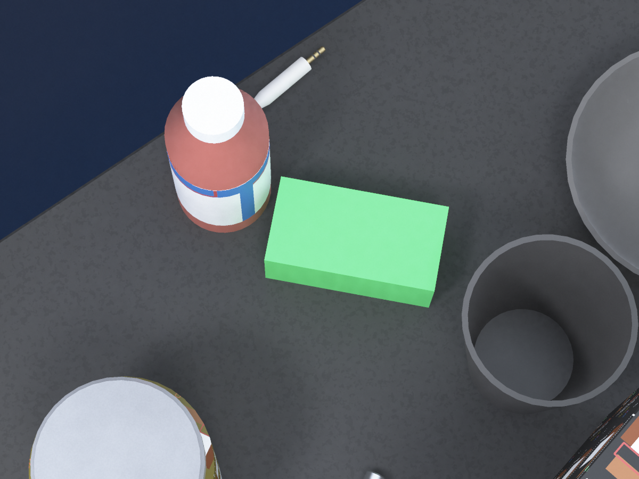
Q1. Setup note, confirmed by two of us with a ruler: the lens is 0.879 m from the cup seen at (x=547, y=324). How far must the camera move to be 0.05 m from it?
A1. 0.829 m.

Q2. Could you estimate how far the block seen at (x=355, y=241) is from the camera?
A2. 0.855 m.

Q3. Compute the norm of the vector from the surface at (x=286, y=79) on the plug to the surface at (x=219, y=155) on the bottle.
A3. 0.127 m.

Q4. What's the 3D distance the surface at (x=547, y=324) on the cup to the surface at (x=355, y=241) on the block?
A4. 0.113 m.

